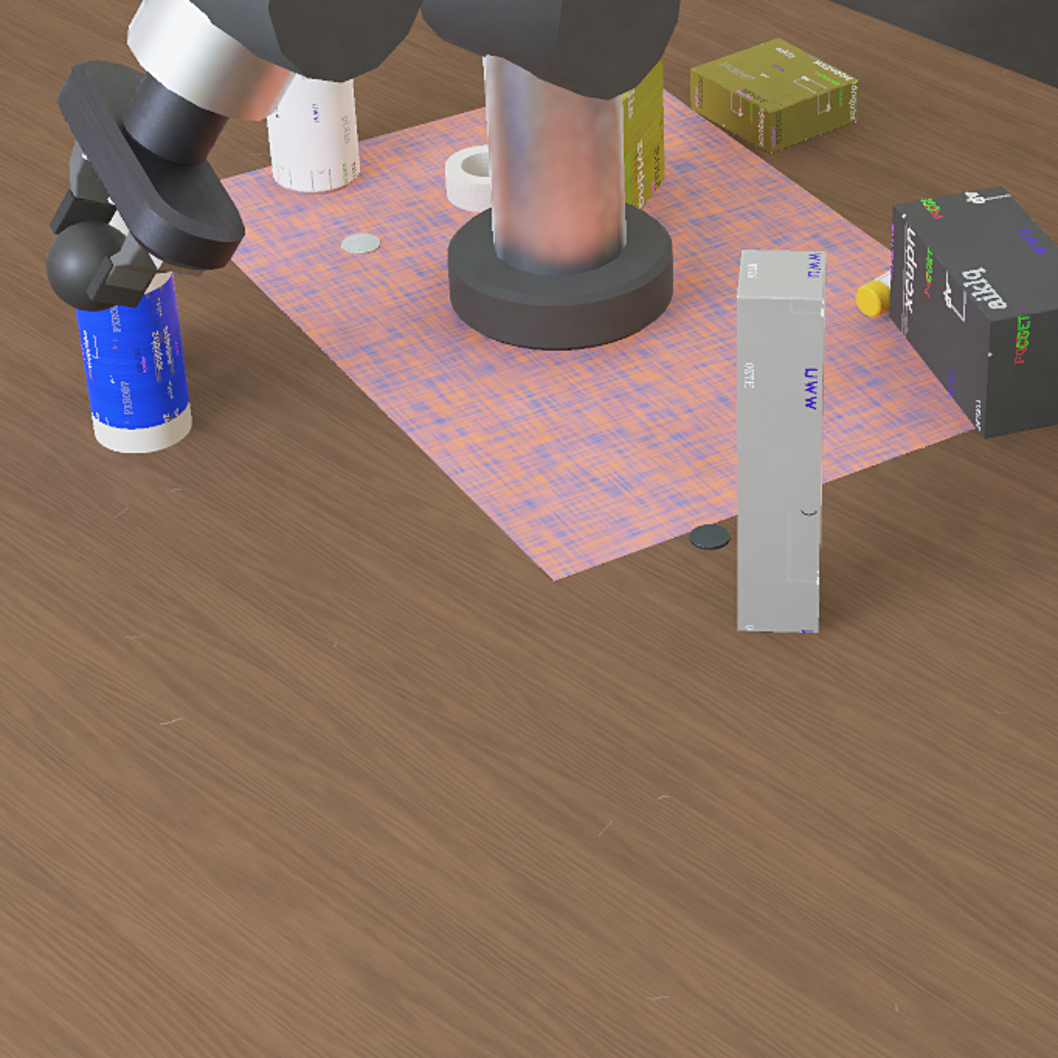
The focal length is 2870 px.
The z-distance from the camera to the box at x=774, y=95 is 178 centimeters.
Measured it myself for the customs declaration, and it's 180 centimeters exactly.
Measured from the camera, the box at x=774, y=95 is 180 centimeters away.
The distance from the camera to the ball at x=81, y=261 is 135 centimeters.
